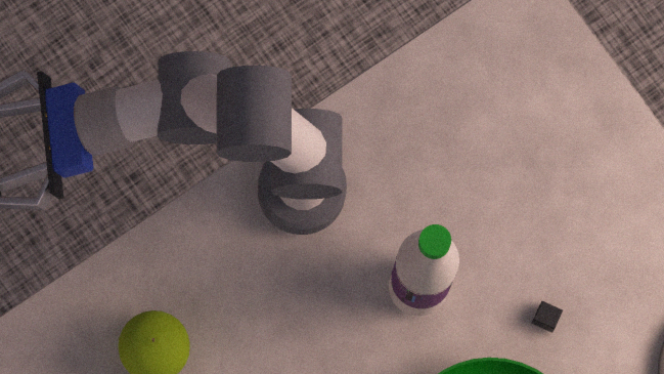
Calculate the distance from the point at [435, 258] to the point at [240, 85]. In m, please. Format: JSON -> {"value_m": 0.26}
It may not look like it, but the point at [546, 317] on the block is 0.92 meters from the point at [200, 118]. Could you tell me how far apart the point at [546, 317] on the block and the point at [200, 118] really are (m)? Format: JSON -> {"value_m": 0.92}
